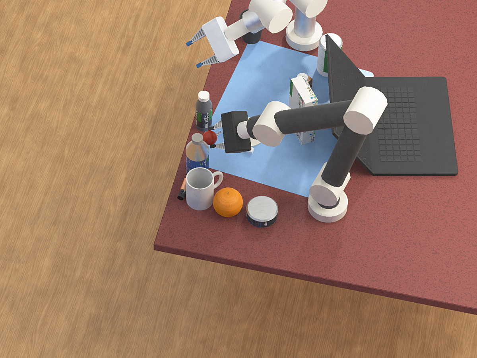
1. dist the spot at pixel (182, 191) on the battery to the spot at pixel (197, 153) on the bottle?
12 cm.
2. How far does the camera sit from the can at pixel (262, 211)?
419 cm.
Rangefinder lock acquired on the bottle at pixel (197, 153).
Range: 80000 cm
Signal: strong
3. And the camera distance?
80000 cm can't be right. It looks like about 419 cm.
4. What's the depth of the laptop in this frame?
441 cm.
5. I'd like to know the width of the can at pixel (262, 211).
8 cm.
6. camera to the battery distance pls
425 cm.
